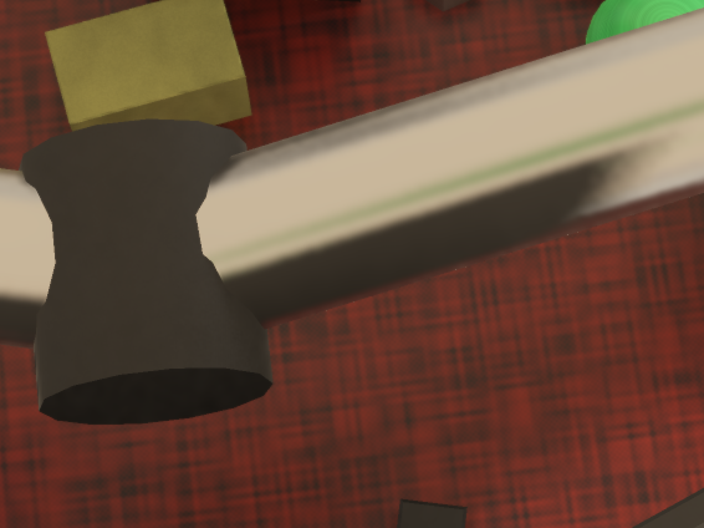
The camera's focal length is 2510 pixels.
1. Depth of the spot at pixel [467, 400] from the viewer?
103 centimeters
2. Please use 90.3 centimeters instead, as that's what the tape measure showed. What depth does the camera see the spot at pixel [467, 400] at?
90.3 centimeters
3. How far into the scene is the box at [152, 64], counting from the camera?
89.2 centimeters
